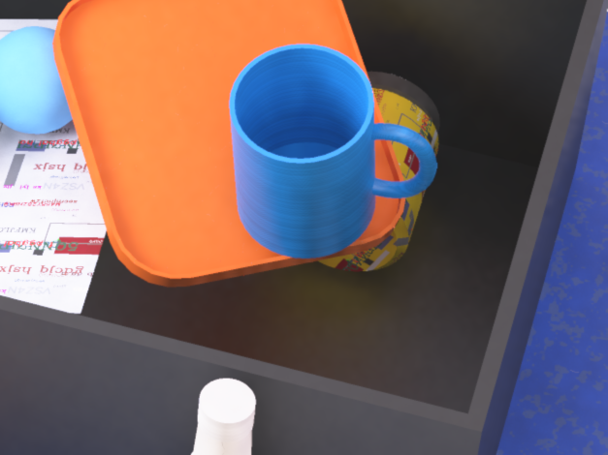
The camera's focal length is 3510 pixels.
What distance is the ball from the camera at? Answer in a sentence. The range from the camera to the ball is 2.14 m.
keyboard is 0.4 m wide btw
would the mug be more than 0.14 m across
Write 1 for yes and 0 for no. 0
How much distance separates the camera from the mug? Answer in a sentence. The depth at the mug is 2.1 m.
